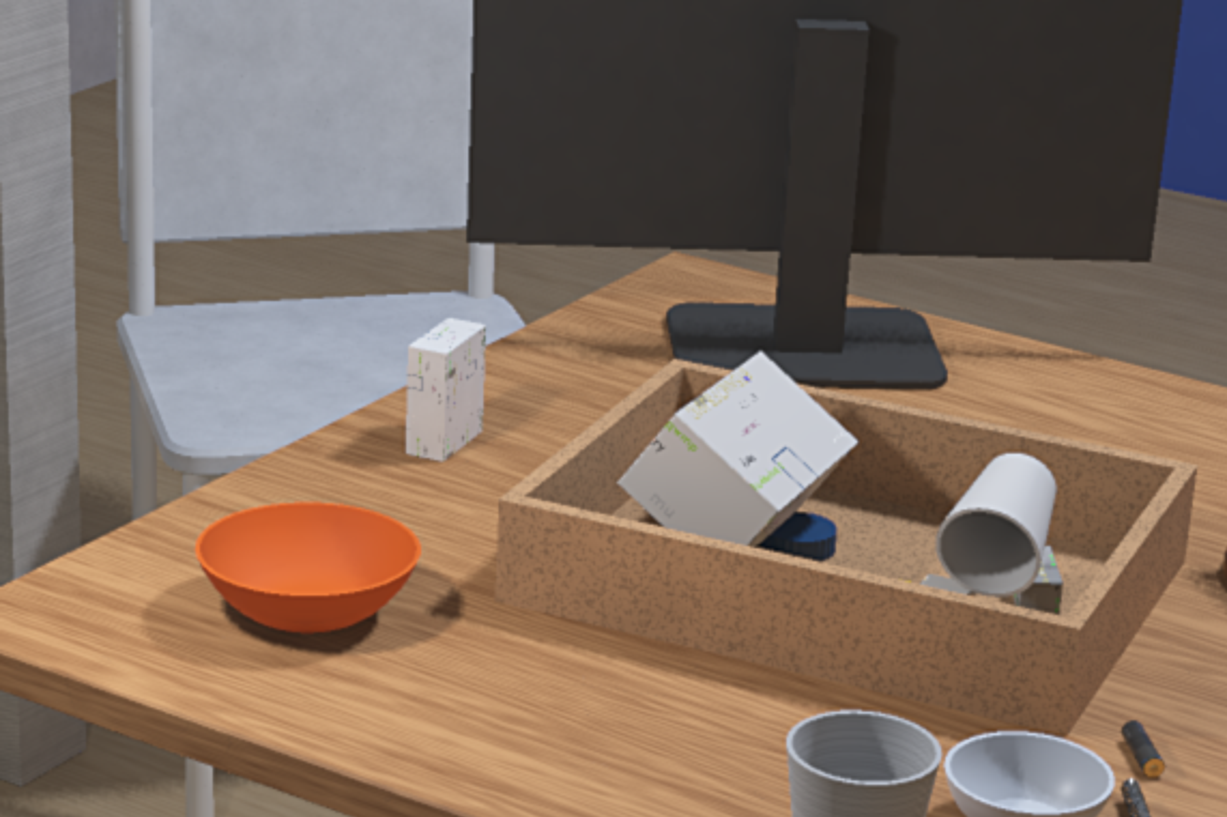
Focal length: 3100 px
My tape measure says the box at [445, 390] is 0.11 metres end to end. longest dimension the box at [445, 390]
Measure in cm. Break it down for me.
True size = 11.0 cm (from the question)
There's nothing to calculate: the length is 11.0 cm.
